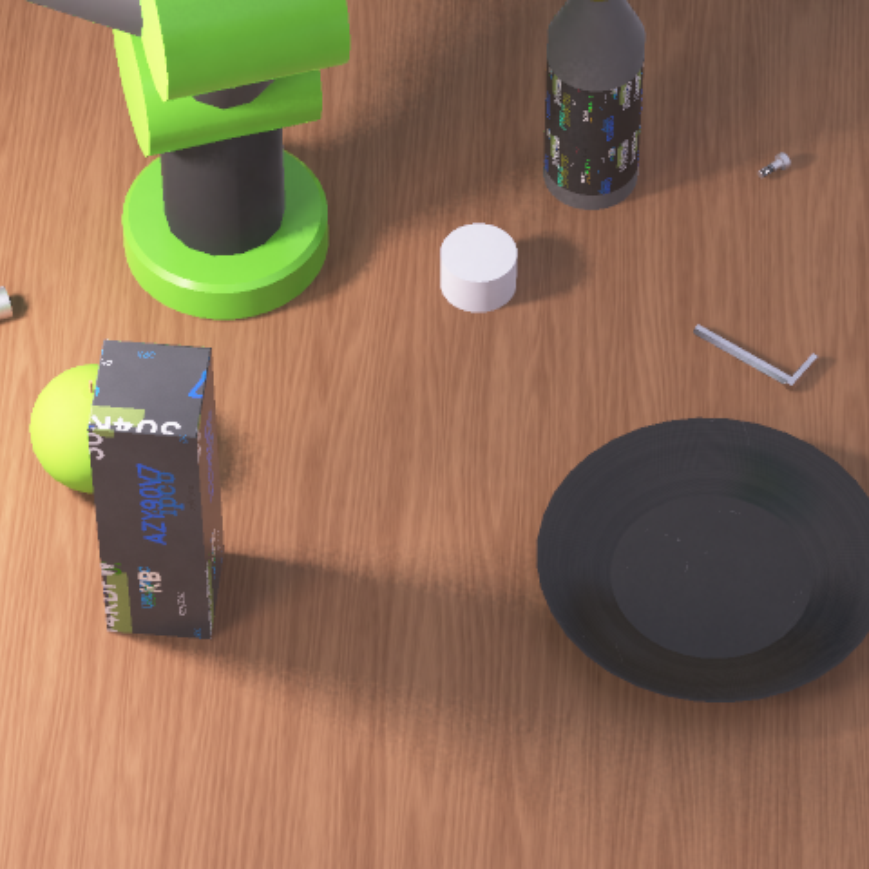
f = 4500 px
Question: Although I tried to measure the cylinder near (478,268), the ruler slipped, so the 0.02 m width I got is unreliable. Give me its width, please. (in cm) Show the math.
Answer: Depth ≈ 292.6 cm
Edges: (440, 268), (515, 268)
Size in pixels = 515 - 440 = 75 px
Physical size = depth · size in pixels / focal length = 292.6 · 75 / 4500 = 4.9 cm
